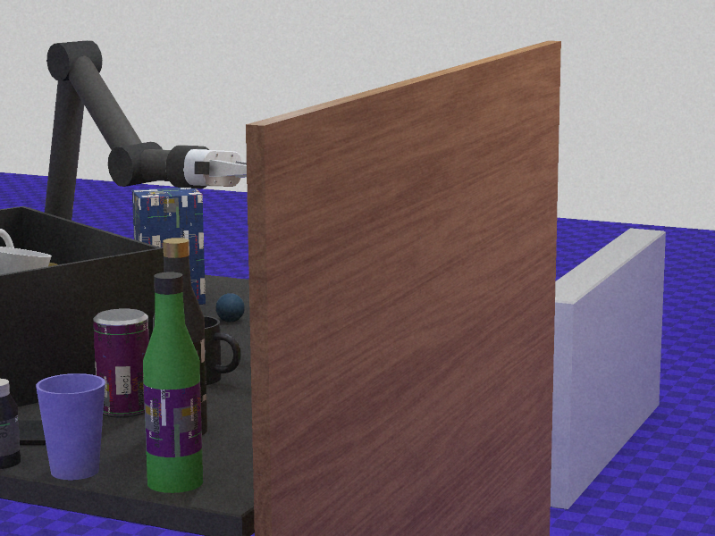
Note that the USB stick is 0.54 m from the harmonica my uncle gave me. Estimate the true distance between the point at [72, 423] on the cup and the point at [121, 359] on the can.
~0.21 m
